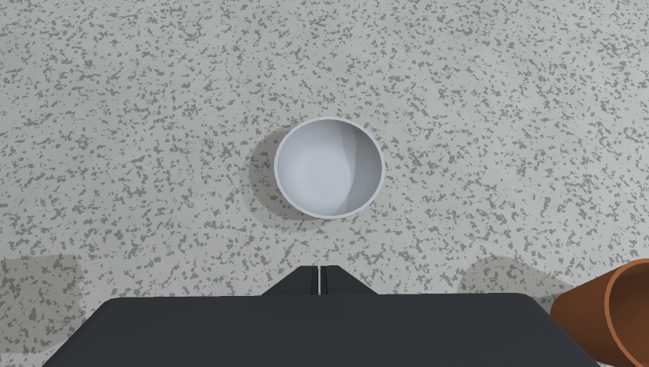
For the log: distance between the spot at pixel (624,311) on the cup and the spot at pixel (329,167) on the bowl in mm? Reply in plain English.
Straight-line distance, the spot at pixel (624,311) on the cup to the spot at pixel (329,167) on the bowl: 280 millimeters.
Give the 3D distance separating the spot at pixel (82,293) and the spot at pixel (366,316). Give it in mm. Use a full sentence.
In the real scene, the spot at pixel (82,293) and the spot at pixel (366,316) are separated by 355 millimeters, point to point.
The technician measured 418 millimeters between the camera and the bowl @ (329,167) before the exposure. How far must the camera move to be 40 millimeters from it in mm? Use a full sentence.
That comes to 378 millimeters.
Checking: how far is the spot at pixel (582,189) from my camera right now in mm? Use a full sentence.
Along the camera's viewing axis, the spot at pixel (582,189) is 423 millimeters out.
